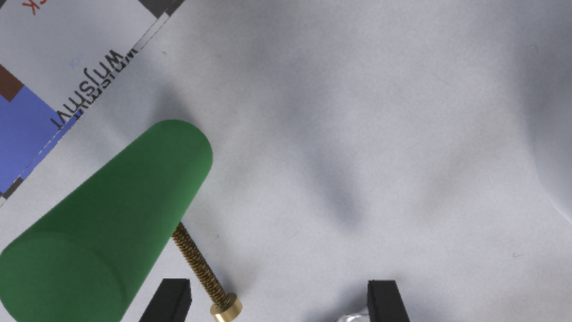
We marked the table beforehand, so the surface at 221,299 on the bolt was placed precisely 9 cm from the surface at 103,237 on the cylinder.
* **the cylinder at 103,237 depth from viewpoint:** 8.8 cm
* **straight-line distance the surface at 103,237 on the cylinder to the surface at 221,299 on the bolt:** 9 cm
